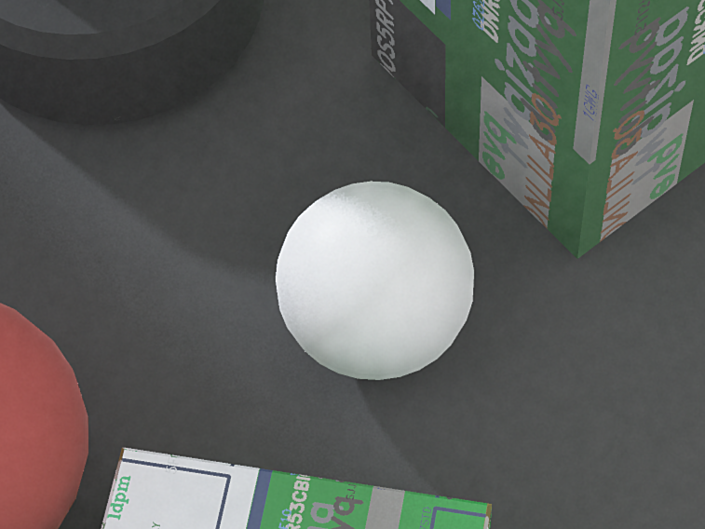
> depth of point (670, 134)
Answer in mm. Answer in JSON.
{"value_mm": 439}
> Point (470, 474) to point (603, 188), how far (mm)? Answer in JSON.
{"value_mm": 69}
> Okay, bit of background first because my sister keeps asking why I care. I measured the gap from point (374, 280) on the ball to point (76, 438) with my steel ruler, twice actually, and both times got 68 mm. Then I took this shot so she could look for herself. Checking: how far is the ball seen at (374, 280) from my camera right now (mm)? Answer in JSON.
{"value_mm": 408}
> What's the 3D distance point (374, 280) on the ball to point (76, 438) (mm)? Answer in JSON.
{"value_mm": 68}
